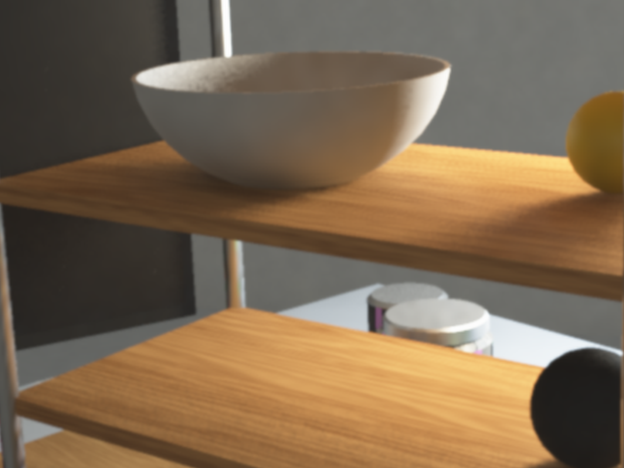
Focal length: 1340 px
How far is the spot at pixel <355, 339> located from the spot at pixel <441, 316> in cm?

9.6 cm

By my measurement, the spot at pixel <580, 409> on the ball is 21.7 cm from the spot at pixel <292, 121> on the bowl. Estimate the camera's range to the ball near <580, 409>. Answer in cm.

69.9 cm

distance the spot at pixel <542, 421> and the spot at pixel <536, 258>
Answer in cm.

13 cm

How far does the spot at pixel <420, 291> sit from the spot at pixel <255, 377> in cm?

36.6 cm

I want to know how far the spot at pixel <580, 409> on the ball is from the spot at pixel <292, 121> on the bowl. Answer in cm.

21.7 cm

